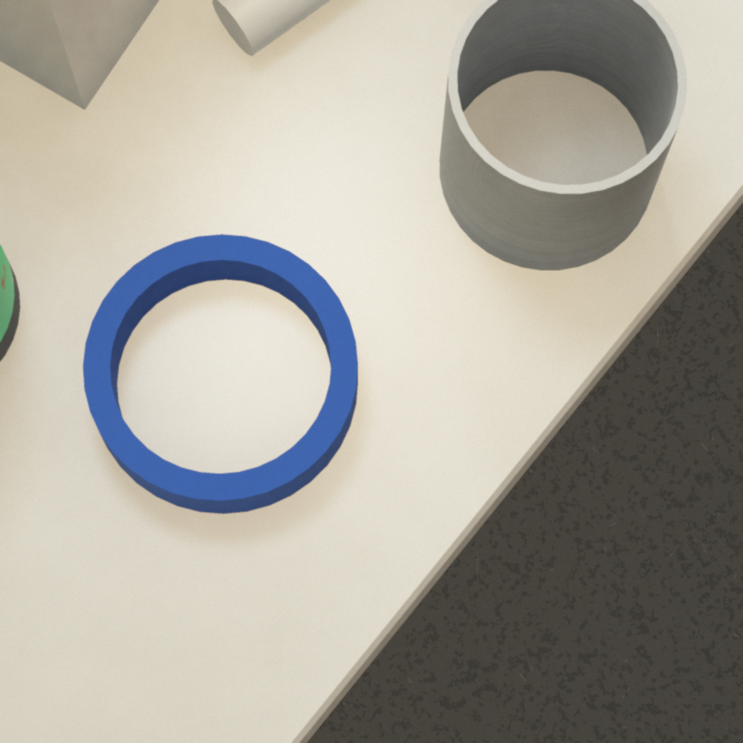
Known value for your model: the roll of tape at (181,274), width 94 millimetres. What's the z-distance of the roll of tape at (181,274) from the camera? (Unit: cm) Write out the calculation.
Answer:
Real span ~ 9.4 cm (as stated)
Edge pixels: (100, 434), (345, 312)
Span in pixels = sqrt((345 - 100)**2 + (434 - 312)**2) = 274 px
Focal length ~ 2240 px
Distance from the camera = focal length * real span / span in pixels = 2240 * 9.4 / 274 = 76.8 cm
